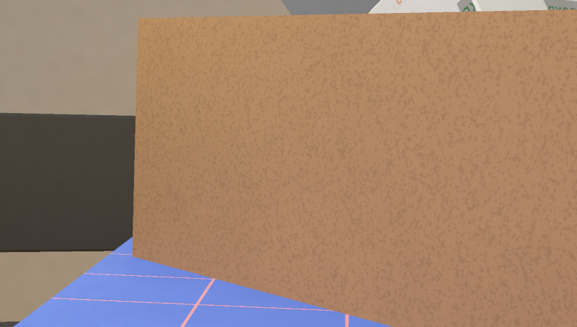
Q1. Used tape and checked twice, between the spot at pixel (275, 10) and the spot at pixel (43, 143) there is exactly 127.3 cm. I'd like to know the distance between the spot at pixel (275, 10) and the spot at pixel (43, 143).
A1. 127.3 cm

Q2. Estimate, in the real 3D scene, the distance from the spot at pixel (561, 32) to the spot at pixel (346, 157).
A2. 8.4 cm

